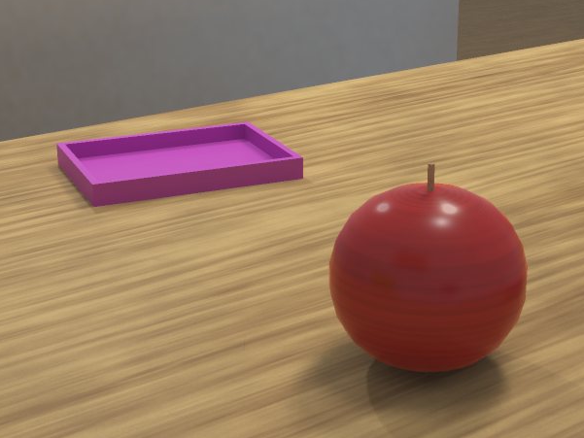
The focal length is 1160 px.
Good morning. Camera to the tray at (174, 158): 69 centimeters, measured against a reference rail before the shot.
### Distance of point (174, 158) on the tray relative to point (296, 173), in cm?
8 centimeters.

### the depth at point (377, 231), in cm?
41 centimeters.

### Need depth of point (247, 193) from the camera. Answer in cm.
64 centimeters.

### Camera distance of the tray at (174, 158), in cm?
69 centimeters.

